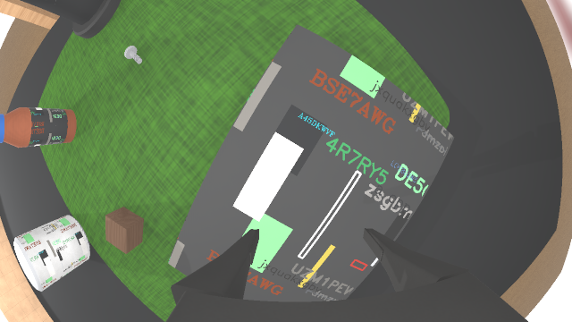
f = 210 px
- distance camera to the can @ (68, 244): 15.6 cm.
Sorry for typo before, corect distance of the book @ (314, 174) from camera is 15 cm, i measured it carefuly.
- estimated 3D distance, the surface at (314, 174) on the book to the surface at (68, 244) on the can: 32.1 cm.
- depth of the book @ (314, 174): 15 cm.
